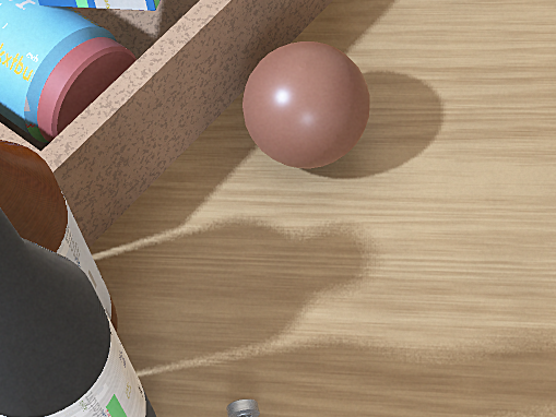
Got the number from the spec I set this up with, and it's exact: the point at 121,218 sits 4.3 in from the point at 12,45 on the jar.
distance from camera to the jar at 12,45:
21.1 in
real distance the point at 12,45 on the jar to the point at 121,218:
4.3 in
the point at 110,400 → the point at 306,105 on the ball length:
7.3 in
